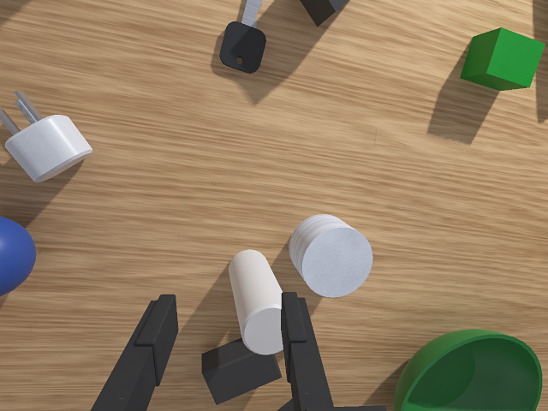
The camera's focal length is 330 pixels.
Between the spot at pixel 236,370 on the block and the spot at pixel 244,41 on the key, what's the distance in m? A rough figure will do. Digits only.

0.2

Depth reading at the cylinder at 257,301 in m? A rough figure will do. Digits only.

0.15

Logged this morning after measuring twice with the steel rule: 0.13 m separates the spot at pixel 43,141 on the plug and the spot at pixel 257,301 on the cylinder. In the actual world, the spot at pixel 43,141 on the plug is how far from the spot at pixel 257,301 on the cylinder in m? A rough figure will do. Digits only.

0.13

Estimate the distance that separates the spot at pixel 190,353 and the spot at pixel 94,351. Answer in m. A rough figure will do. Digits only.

0.06

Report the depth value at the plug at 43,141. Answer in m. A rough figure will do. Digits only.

0.16

